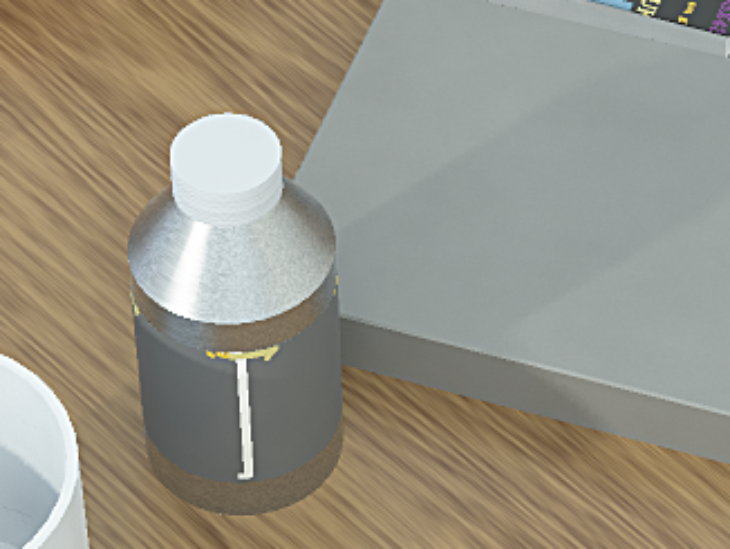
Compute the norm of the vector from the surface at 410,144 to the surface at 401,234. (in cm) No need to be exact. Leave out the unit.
4
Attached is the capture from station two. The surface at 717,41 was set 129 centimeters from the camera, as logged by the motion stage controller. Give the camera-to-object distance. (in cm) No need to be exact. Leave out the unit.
129
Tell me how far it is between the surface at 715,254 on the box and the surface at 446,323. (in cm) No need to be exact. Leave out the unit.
8
